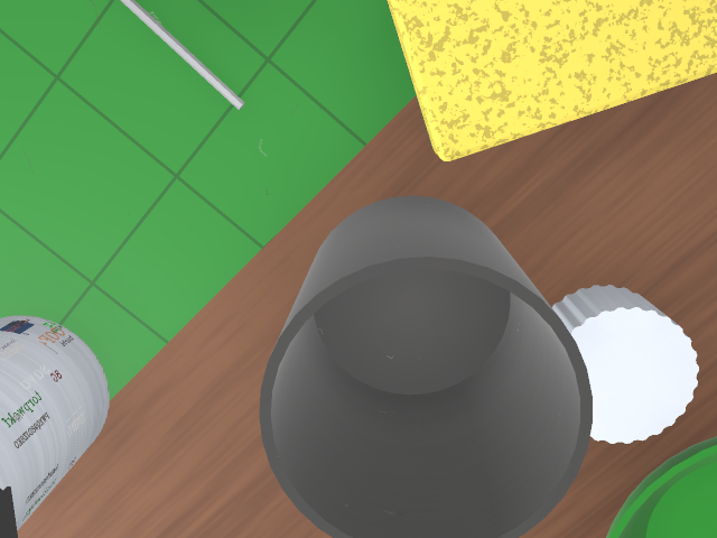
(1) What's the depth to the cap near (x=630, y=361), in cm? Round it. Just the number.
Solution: 25
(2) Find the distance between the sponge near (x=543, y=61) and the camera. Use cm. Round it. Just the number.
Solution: 22
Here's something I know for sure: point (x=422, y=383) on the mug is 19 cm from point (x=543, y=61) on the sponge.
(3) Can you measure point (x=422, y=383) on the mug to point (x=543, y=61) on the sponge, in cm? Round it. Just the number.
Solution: 19
